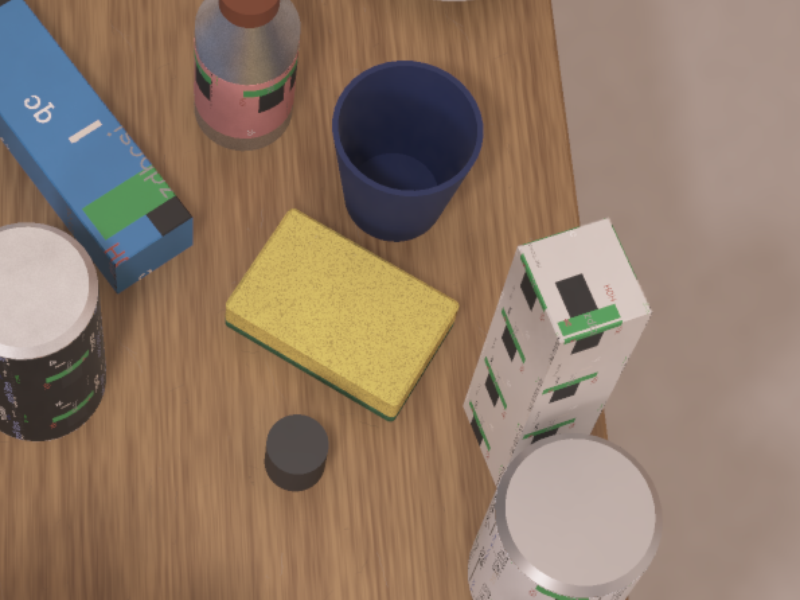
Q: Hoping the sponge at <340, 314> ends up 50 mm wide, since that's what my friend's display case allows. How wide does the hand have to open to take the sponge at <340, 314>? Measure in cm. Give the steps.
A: Distance from the camera ~ 108.0 cm
Endpoints: (305, 372), (374, 254)
Size in the image = sqrt((374 - 305)**2 + (372 - 254)**2) = 137 px
Focal length ~ 2170 px
Physical size = distance from the camera * size in the image / focal length = 108.0 * 137 / 2170 = 6.8 cm
